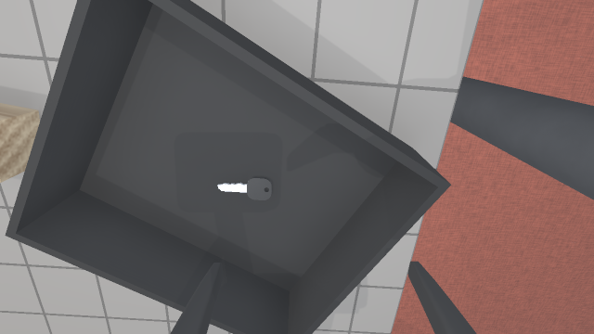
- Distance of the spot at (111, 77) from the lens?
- ~0.187 m
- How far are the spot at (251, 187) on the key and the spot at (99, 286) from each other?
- ~0.181 m
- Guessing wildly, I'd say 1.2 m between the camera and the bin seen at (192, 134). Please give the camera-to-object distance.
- ~0.217 m
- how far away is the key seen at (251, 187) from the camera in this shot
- ~0.231 m
